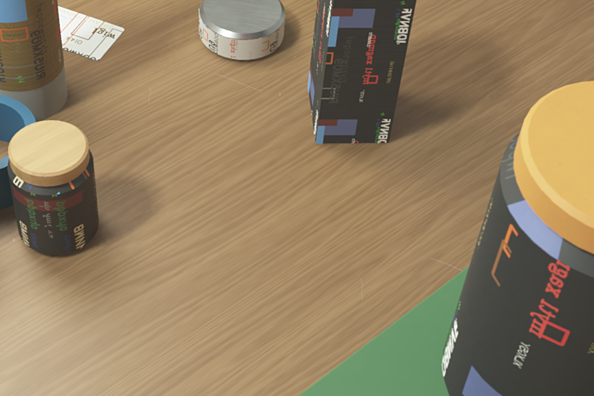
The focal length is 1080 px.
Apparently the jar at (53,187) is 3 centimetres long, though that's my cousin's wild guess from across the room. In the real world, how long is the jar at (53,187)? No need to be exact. 11 centimetres
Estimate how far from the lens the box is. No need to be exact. 91 centimetres
